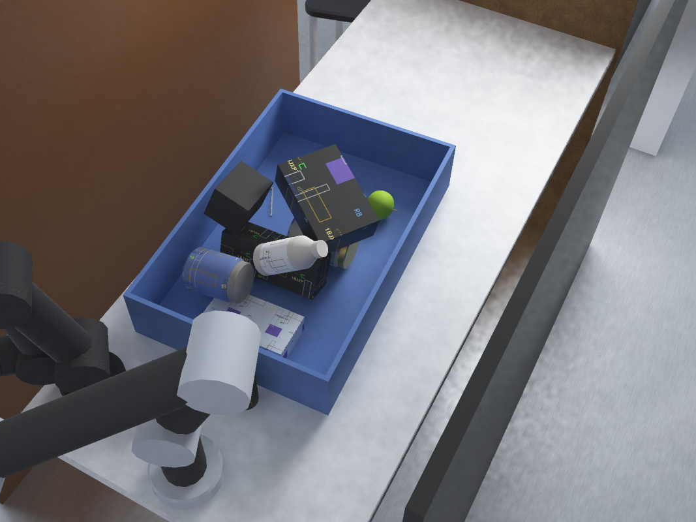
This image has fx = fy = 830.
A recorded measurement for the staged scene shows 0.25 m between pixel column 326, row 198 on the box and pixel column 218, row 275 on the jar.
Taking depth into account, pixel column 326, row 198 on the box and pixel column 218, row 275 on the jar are 0.25 m apart.
